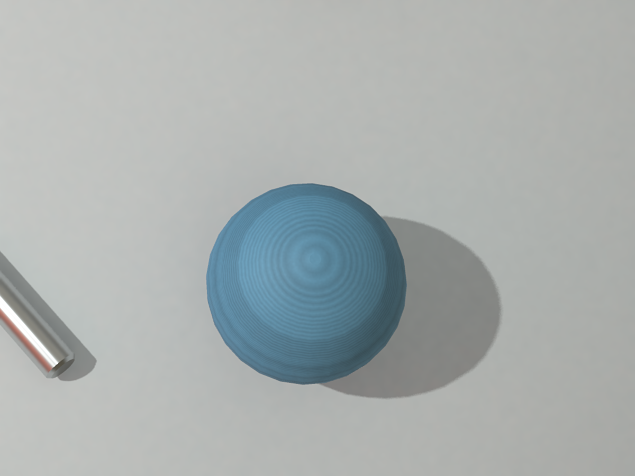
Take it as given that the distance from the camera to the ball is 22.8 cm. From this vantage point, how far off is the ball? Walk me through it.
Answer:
Depth = 22.8 cm (from the question)
Answer: 22.8 cm
